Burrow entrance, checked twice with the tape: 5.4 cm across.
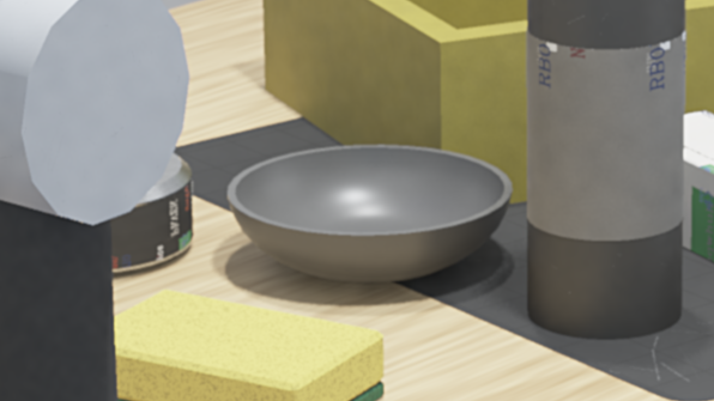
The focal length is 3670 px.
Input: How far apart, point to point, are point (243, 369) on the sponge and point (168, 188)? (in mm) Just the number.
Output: 187
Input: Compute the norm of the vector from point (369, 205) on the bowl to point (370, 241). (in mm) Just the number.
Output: 100
